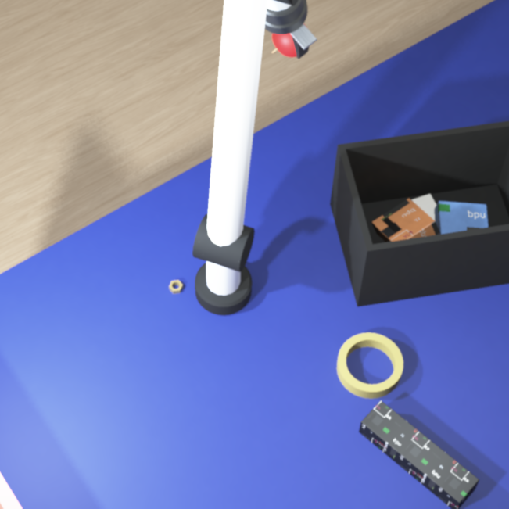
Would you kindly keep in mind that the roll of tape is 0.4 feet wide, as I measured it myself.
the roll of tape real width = 0.4 feet
